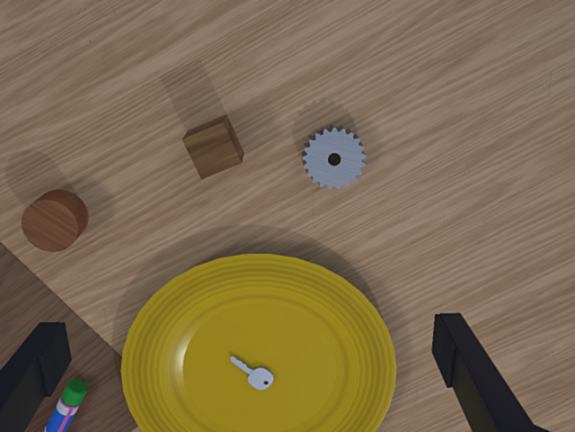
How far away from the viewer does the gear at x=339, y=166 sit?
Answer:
39.3 centimeters.
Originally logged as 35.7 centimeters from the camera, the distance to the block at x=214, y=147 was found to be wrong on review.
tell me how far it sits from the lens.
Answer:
37.1 centimeters.
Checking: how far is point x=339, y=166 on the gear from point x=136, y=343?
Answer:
20.9 centimeters.
